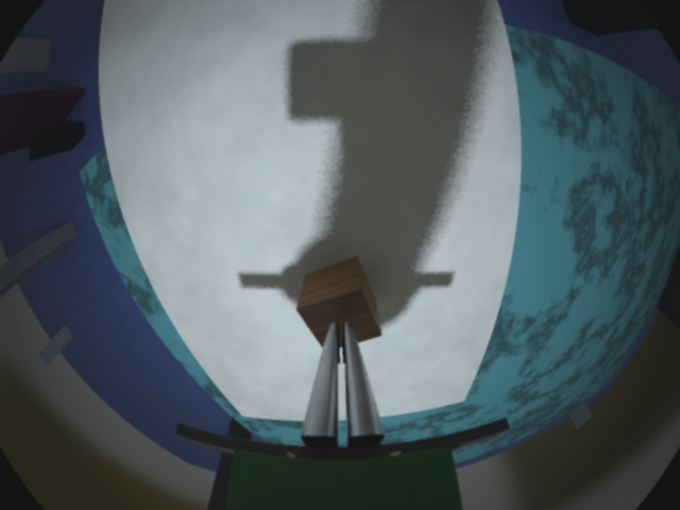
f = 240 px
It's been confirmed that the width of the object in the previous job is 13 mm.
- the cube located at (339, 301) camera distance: 123 mm.
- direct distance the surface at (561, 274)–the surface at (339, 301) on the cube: 212 mm.
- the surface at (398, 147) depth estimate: 122 mm.
